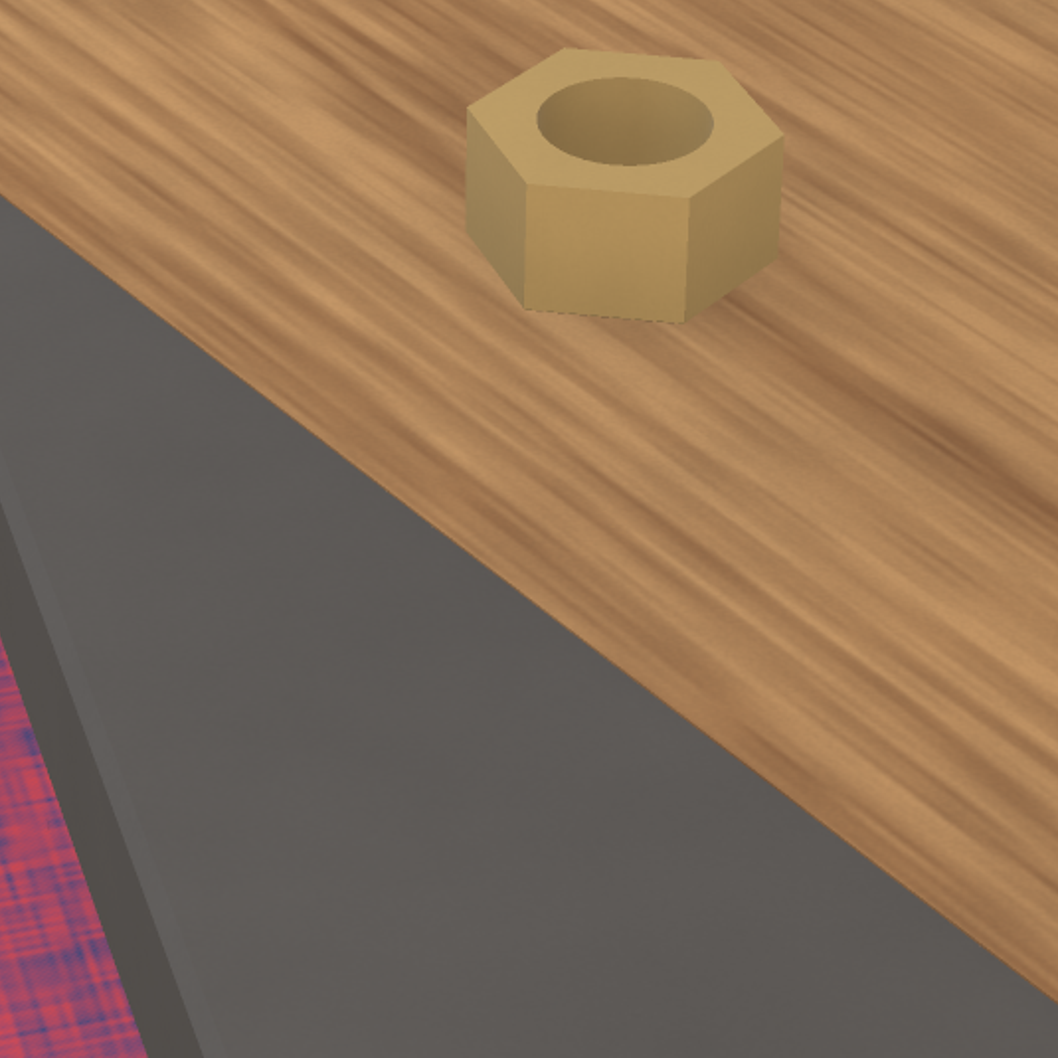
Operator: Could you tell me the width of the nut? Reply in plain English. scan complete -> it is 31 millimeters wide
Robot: The width across the nut works out to 31 millimeters.
